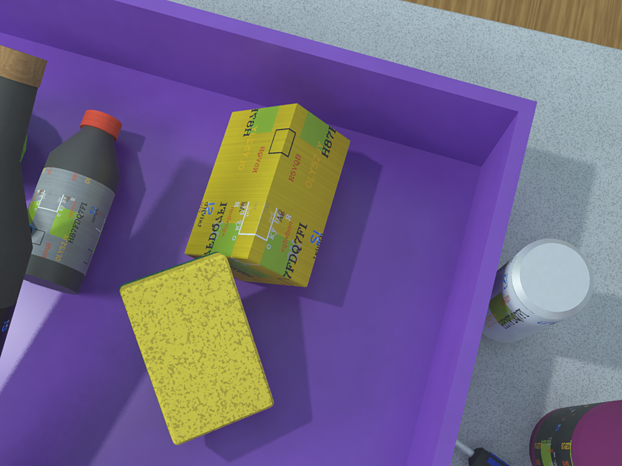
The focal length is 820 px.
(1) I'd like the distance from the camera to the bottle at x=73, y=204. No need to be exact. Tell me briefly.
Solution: The distance between the lens and the bottle at x=73, y=204 is 61 centimetres.
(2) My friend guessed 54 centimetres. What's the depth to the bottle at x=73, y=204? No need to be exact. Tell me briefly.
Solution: The camera sees the bottle at x=73, y=204 at a depth of 61 centimetres.
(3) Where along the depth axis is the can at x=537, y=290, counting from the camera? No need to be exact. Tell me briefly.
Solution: The can at x=537, y=290 has a depth from the camera of 52 centimetres.
